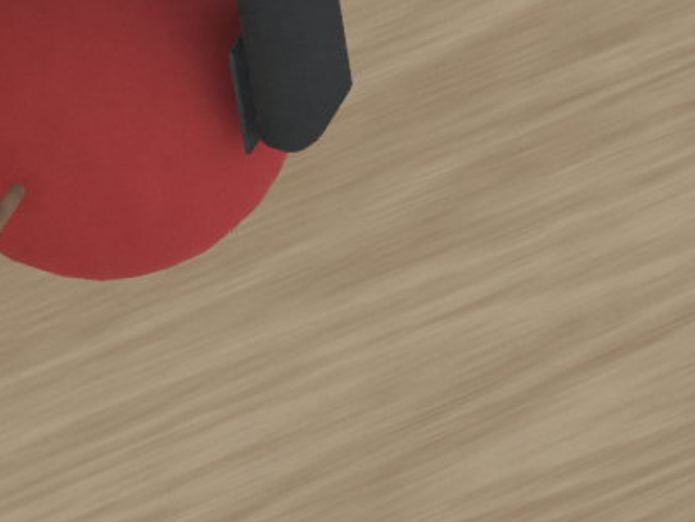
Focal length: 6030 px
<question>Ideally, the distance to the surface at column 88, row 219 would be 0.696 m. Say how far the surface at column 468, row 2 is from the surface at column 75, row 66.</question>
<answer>Close to 0.185 m.</answer>
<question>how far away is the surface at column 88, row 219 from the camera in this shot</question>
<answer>Maybe 0.903 m.</answer>
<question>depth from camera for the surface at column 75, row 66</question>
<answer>About 0.892 m from the camera.</answer>
